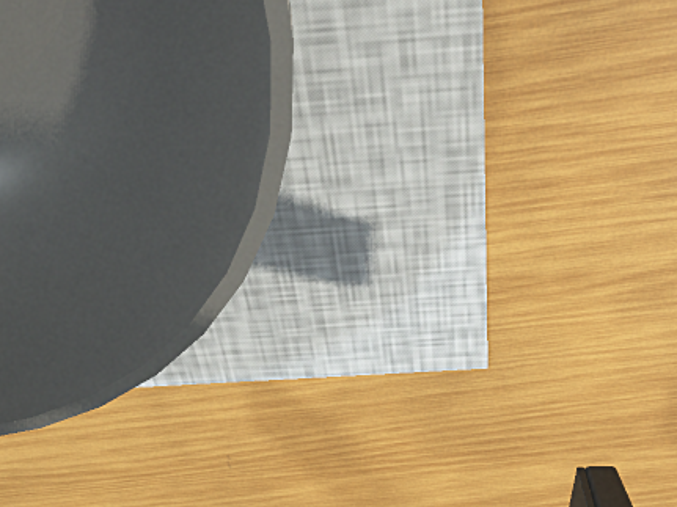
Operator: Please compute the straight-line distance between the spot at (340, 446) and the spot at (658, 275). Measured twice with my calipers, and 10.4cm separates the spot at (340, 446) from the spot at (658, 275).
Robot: 10.4cm
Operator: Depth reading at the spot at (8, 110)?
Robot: 17.7cm
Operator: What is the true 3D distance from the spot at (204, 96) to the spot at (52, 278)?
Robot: 5.3cm
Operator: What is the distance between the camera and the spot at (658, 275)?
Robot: 19.9cm
